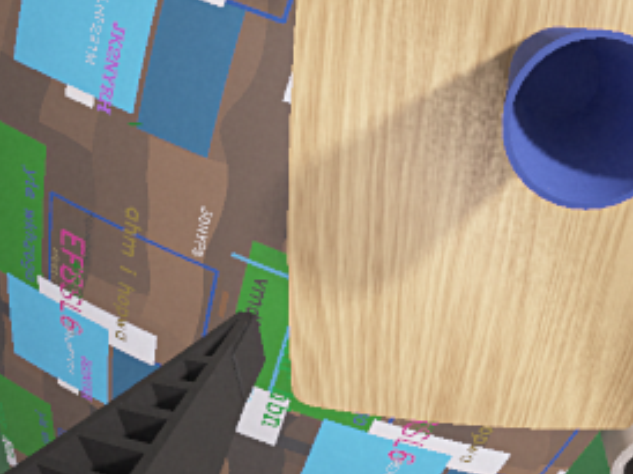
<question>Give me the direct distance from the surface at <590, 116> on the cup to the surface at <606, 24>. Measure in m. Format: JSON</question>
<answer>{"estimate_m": 0.051}</answer>
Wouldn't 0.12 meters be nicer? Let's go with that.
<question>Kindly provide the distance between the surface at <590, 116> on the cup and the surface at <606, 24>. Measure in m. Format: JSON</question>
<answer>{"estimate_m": 0.051}</answer>
